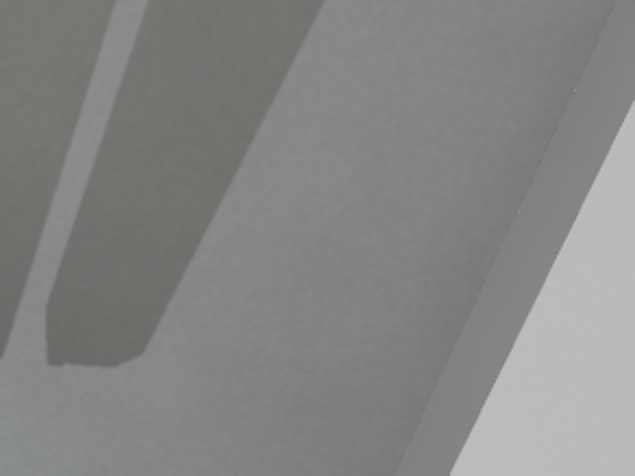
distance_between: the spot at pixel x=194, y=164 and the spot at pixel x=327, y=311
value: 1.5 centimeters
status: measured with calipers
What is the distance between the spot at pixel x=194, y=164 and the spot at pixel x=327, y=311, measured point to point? 1.5 centimeters
